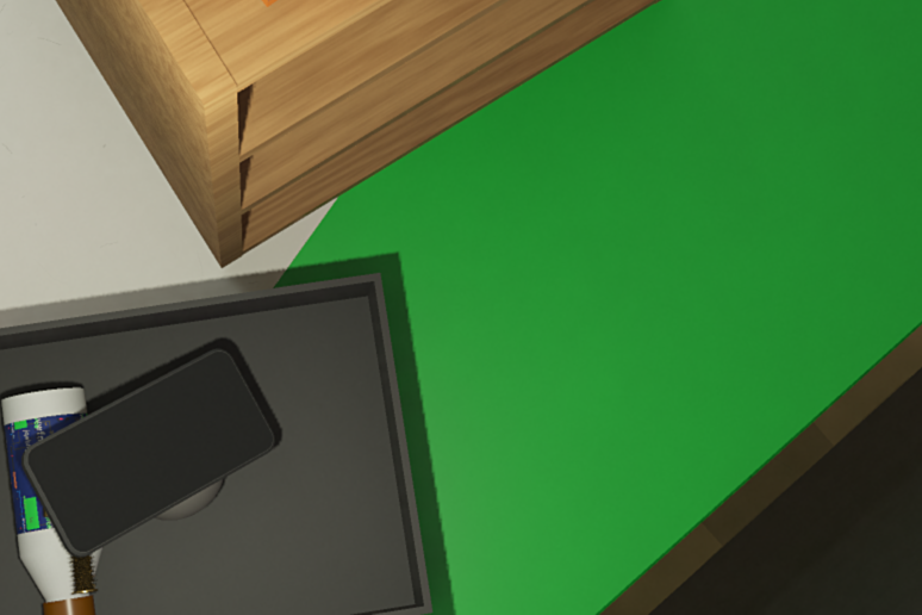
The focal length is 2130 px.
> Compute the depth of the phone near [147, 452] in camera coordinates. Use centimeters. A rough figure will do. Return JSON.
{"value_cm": 123}
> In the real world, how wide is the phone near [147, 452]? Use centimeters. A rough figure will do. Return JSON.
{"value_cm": 7}
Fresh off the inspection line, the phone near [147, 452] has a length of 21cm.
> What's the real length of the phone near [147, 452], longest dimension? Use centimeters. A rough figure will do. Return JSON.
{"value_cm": 21}
